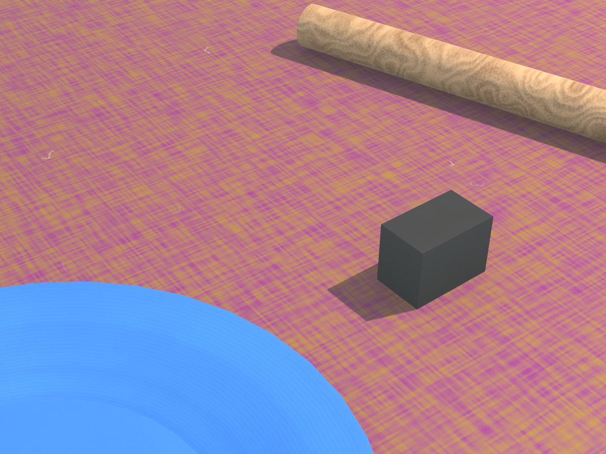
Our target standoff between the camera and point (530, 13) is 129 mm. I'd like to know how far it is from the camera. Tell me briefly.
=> That's 640 mm.
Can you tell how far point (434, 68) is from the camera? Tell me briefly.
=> It's roughly 545 mm from the lens.
